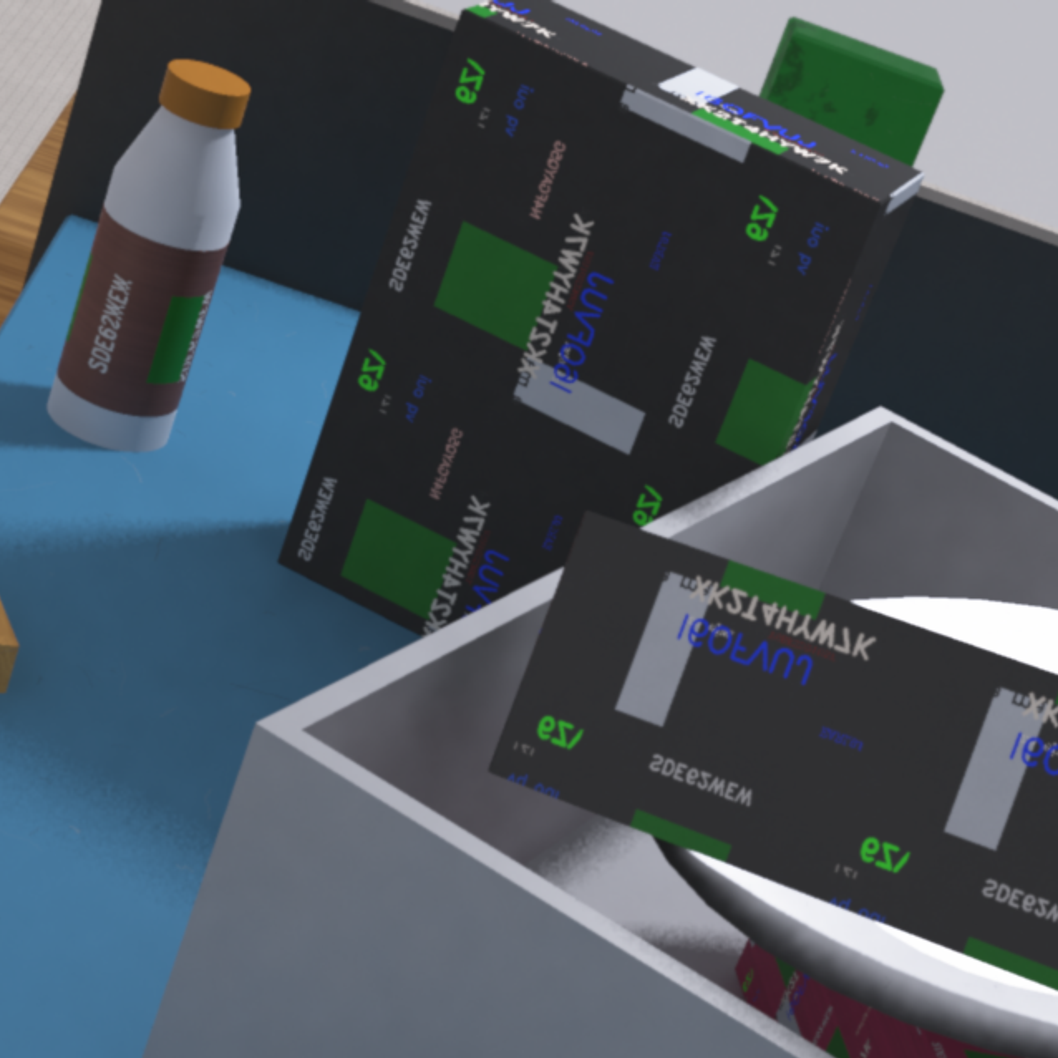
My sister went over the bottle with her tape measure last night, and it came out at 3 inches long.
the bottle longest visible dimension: 3 inches
